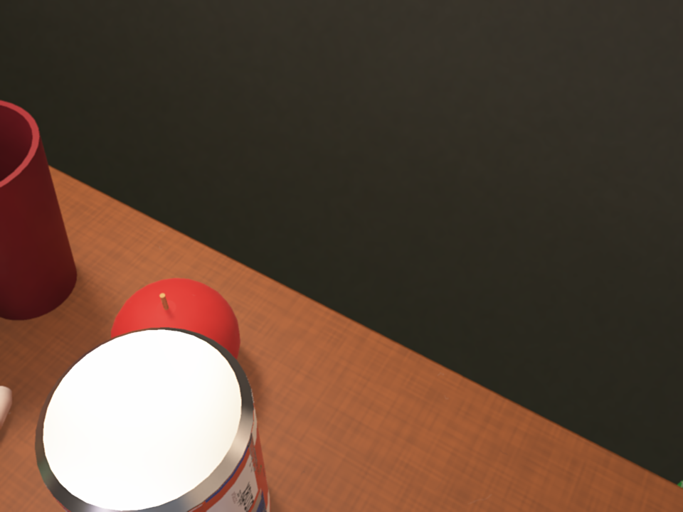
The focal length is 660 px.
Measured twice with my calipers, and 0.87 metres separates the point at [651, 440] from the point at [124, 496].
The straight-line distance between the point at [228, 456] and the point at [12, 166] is 0.24 metres.
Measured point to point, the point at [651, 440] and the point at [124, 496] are 0.87 metres apart.
